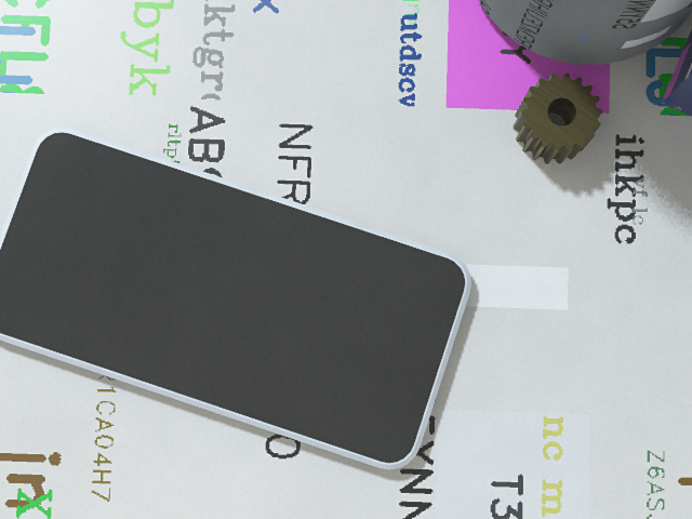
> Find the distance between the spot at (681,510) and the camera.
Approx. 400 mm.
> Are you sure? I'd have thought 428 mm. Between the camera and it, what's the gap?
Approx. 400 mm.
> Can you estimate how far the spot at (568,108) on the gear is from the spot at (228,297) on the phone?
Approx. 120 mm.
